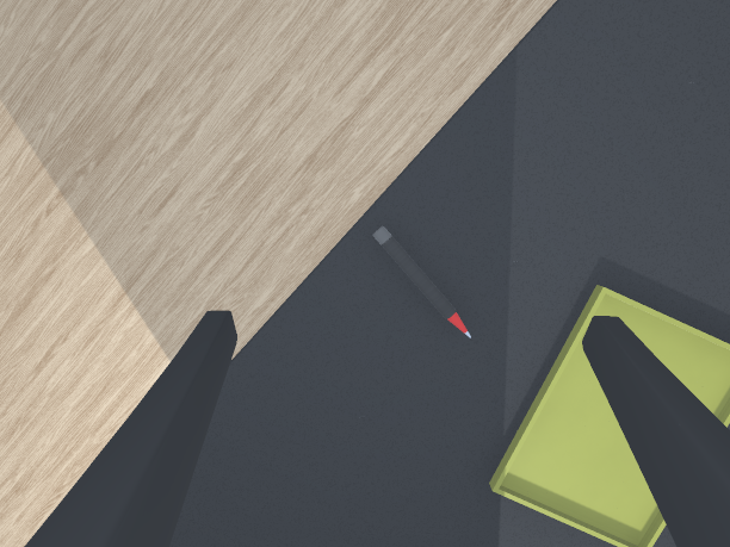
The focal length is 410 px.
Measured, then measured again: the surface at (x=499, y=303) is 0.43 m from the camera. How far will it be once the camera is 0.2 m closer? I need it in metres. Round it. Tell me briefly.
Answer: That comes to 0.23 m.
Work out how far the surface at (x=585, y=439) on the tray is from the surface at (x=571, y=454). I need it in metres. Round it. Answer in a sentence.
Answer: The straight-line distance between the surface at (x=585, y=439) on the tray and the surface at (x=571, y=454) is 0.02 m.
